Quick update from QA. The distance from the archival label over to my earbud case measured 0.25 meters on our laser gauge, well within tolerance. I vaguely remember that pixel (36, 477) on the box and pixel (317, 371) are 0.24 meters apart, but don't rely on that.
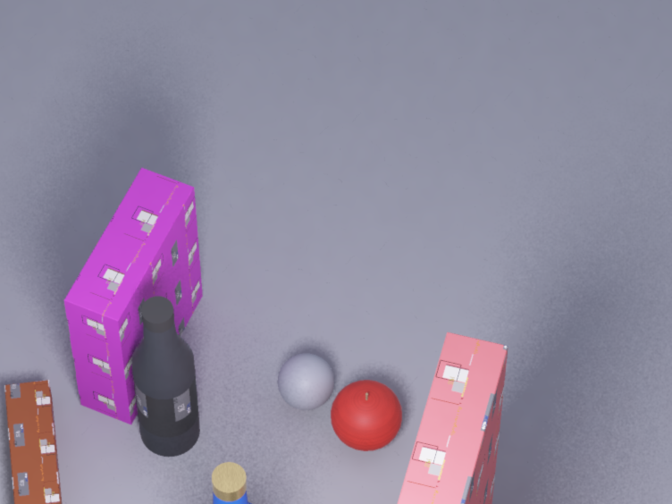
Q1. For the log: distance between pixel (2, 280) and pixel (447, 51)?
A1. approx. 0.55 meters

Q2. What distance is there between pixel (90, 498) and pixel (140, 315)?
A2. approx. 0.2 meters

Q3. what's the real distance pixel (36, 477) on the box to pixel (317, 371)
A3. approx. 0.3 meters

